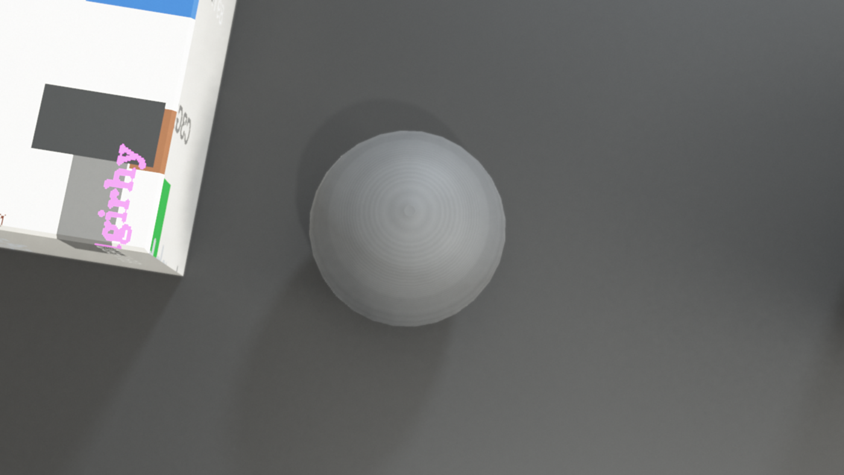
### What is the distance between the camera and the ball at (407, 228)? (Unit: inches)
7.9

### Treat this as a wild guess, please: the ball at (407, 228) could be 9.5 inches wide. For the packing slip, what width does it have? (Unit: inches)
1.5

